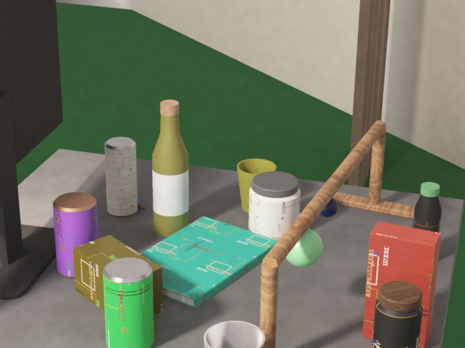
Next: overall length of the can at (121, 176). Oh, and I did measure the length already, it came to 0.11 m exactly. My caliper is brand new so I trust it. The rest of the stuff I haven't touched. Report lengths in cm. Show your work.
Real size = 11.0 cm (as stated)
So the length is 11.0 cm.
